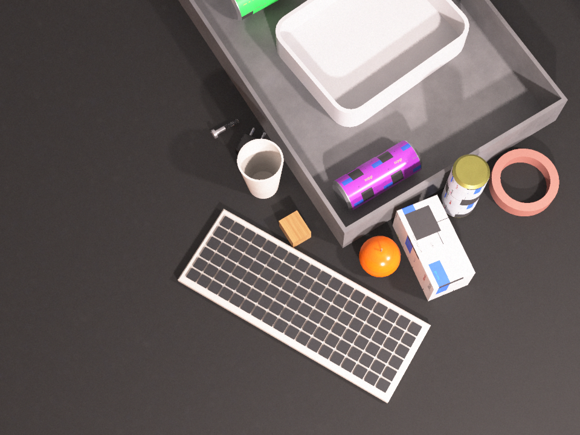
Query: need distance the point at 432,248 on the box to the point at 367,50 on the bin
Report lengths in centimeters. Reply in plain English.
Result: Straight line: 37 centimetres.
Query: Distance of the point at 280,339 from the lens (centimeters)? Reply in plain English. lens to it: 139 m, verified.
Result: Roughly 139 centimetres. The 139 m figure must have the wrong number or unit.
